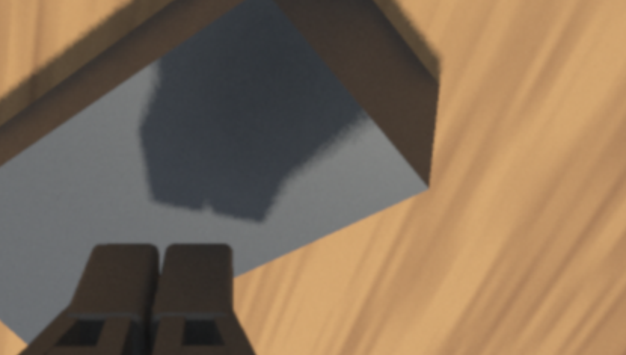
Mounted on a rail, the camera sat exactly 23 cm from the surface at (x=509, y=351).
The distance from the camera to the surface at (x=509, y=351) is 23 cm.
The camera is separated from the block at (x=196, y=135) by 16.1 cm.
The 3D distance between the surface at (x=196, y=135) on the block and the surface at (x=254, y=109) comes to 1.3 cm.
